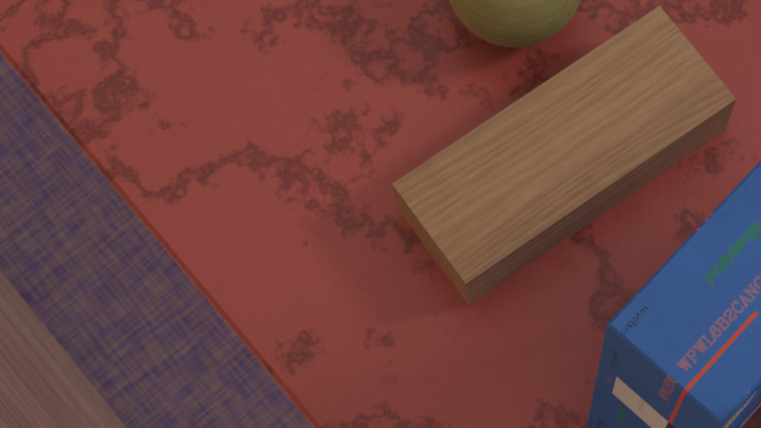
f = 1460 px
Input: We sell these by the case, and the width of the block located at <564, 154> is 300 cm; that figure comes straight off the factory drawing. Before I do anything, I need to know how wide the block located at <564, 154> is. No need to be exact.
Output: About 6 cm, going by the photo. Is 300 cm a typo?
